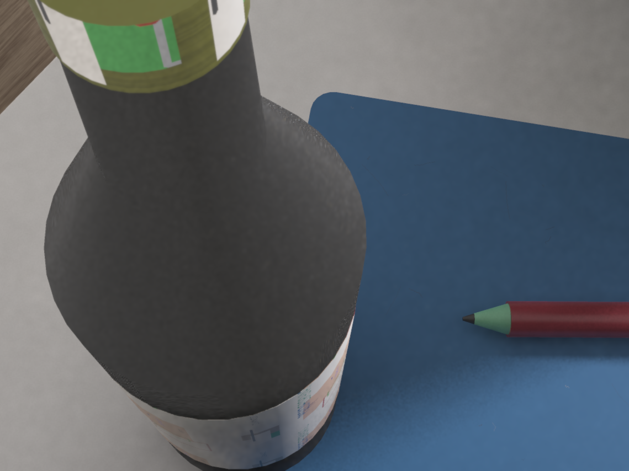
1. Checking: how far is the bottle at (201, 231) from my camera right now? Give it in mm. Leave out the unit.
180
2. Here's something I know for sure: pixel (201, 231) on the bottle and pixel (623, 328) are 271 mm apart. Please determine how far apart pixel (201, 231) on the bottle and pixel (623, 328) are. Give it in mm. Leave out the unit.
271
